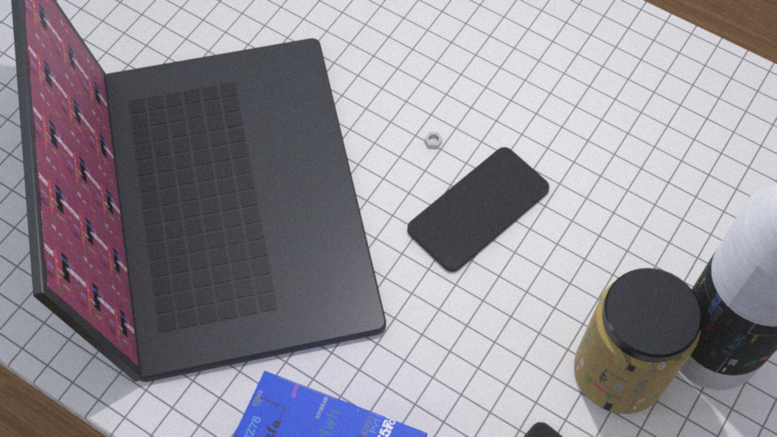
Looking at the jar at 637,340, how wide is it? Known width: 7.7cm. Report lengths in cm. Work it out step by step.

Real size = 7.7 cm (your figure)
There's nothing to calculate: the width is 7.7 cm.
